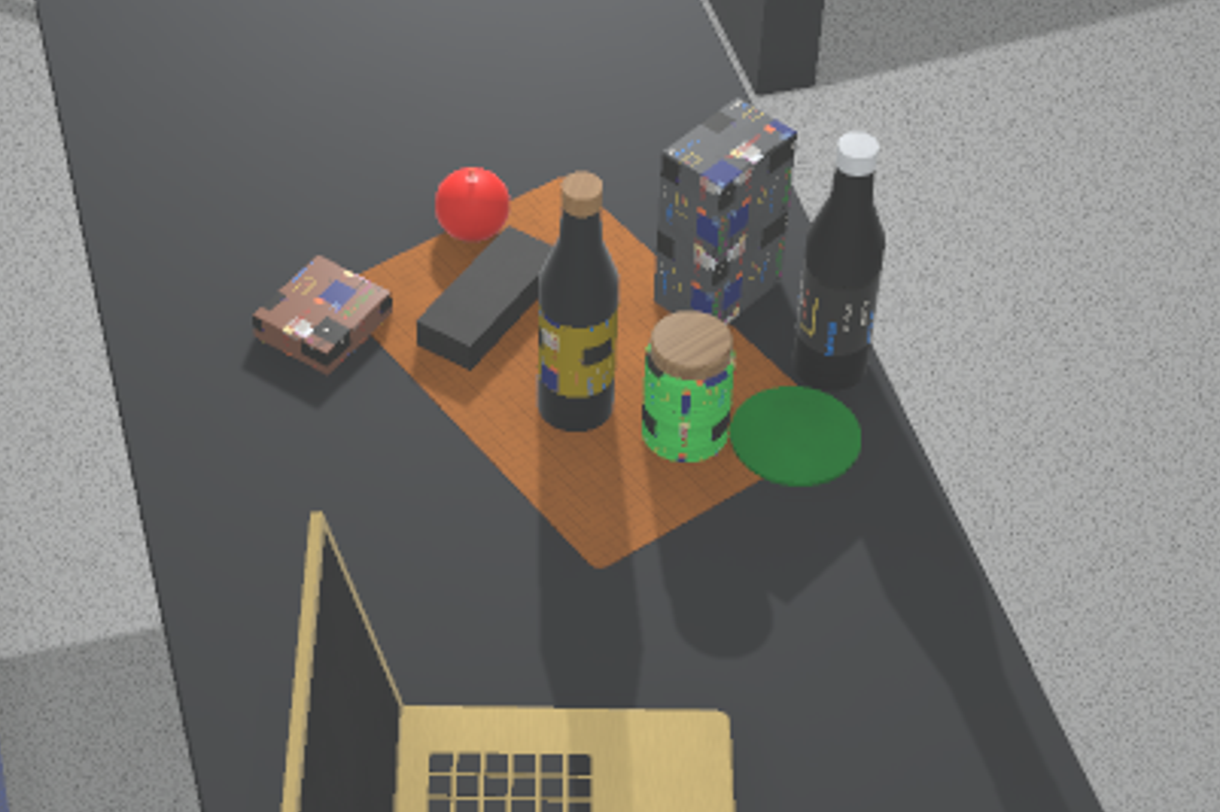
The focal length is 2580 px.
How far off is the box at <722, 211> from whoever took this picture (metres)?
Approximately 2 meters.
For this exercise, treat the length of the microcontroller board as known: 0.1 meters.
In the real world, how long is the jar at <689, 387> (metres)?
Approximately 0.1 meters.
